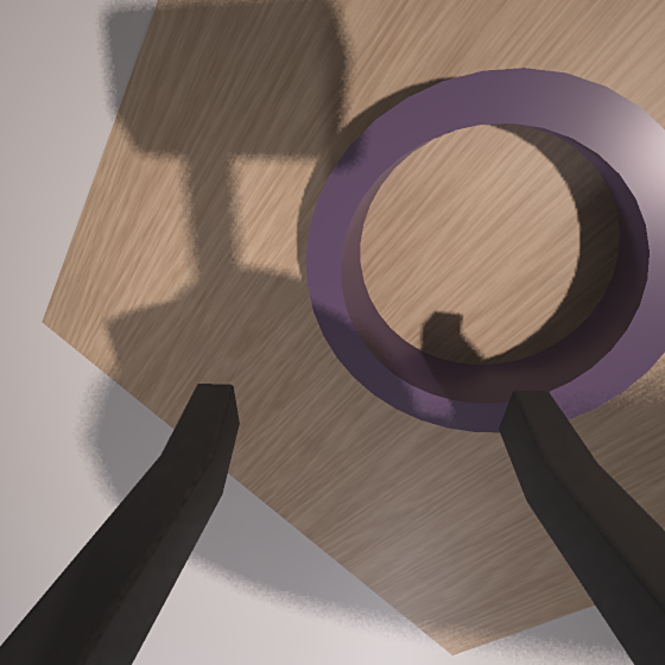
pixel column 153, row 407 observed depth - 208 mm.
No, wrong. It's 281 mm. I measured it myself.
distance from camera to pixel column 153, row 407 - 281 mm.
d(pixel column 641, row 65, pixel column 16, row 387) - 402 mm.
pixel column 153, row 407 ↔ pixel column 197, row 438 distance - 186 mm.
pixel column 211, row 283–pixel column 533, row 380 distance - 161 mm.
